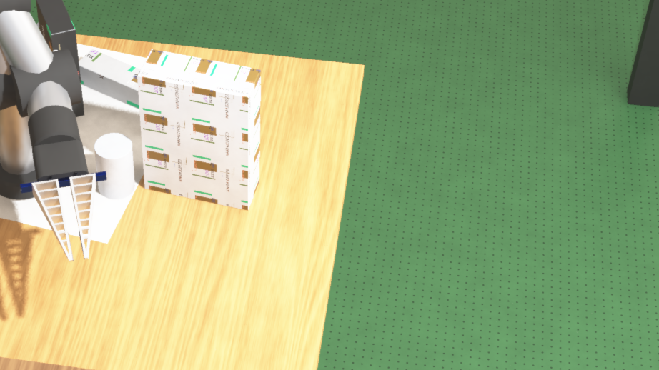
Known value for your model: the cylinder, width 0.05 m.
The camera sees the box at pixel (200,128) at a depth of 1.85 m.
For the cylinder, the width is 0.05 m.
